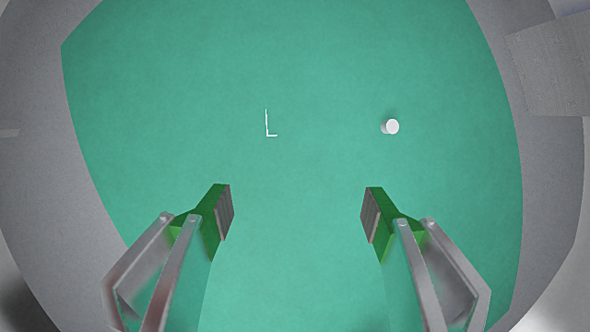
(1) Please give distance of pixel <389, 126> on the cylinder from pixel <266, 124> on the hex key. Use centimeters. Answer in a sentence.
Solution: As the crow flies, pixel <389, 126> on the cylinder to pixel <266, 124> on the hex key is 18 centimetres.
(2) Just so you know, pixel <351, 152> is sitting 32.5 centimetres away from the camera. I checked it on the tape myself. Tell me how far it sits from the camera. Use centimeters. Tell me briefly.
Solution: The distance from the camera to pixel <351, 152> is 32.5 centimetres.
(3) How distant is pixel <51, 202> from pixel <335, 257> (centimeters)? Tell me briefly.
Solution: From pixel <335, 257> to pixel <51, 202> it is 219.5 centimetres.
